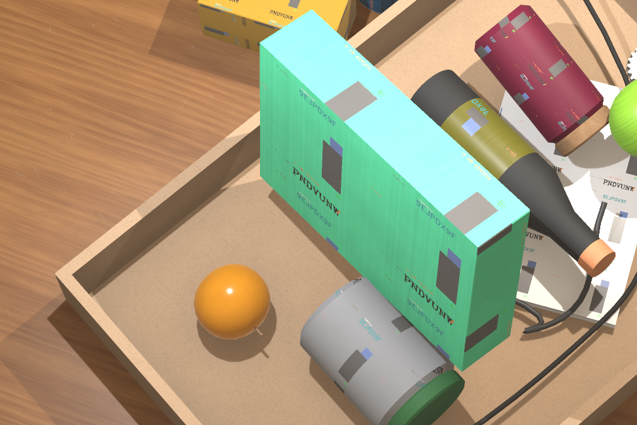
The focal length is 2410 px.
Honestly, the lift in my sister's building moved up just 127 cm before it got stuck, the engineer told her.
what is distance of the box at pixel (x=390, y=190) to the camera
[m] 1.96 metres
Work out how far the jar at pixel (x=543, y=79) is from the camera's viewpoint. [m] 2.15 metres
